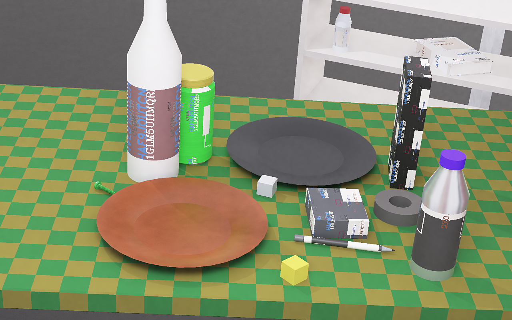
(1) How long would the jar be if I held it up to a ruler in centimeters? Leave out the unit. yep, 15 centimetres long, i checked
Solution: 15
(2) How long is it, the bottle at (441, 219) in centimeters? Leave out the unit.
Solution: 16.9
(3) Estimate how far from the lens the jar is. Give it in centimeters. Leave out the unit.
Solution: 125.4
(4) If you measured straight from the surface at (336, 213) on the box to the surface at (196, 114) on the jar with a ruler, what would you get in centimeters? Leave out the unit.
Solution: 26.1
